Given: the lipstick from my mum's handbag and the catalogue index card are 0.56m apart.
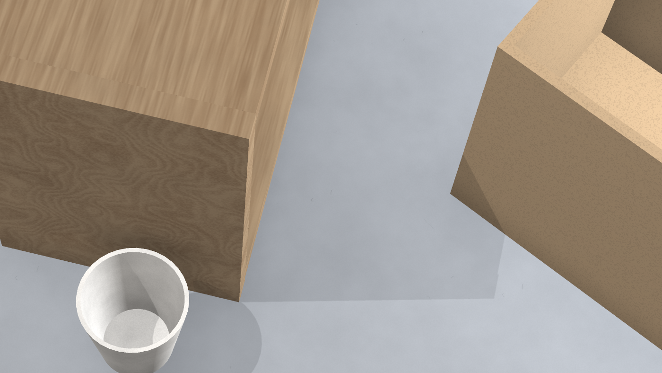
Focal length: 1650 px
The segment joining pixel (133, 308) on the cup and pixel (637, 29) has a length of 0.445m.
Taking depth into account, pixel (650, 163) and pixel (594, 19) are 0.247m apart.
